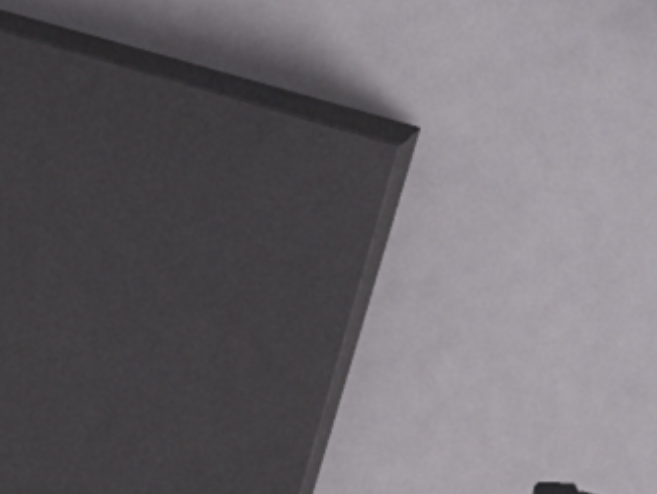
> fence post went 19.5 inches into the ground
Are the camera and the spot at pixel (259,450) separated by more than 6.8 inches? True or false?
True
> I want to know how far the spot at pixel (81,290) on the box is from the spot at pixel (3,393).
Around 2.2 inches
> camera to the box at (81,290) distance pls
Around 8.1 inches
